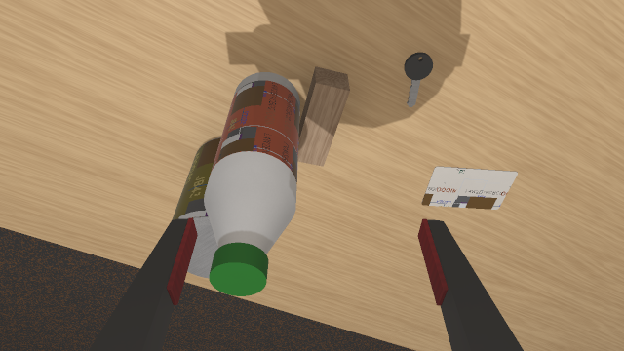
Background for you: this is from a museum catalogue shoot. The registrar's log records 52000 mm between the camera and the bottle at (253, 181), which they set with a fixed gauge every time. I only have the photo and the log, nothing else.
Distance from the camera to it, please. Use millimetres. It looks closer to 229 mm, so I'd double-check that 52000 mm.
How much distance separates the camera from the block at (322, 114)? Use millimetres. It's roughly 322 mm from the lens.
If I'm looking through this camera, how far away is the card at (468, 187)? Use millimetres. Depth: 412 mm.
